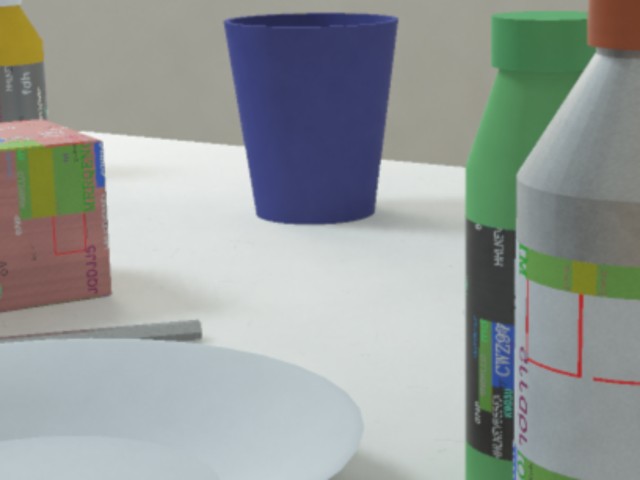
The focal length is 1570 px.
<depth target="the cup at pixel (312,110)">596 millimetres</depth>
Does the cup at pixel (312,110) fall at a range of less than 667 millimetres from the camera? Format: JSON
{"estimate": true}
